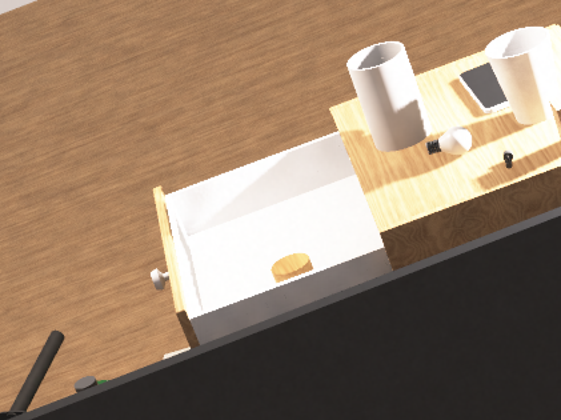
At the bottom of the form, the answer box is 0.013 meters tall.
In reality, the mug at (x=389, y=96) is 0.07 meters wide.
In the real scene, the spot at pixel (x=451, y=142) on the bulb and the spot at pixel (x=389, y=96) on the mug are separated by 0.11 meters, point to point.
